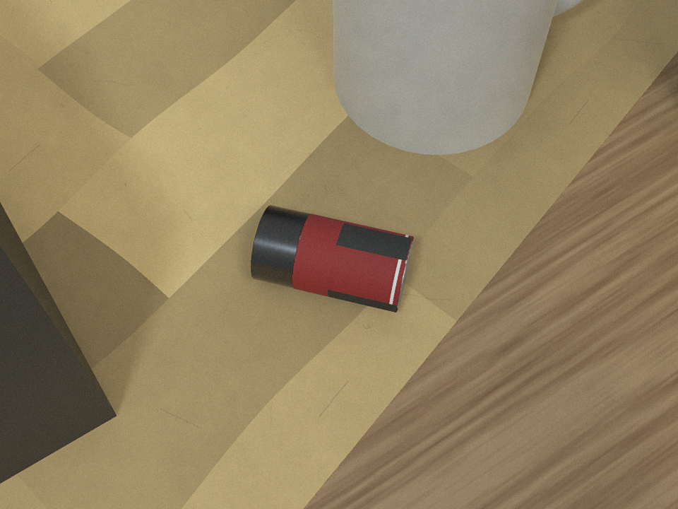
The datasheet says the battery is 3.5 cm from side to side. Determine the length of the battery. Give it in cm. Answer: 7 cm.
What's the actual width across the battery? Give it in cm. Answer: I'll go with the given 3.5 cm.
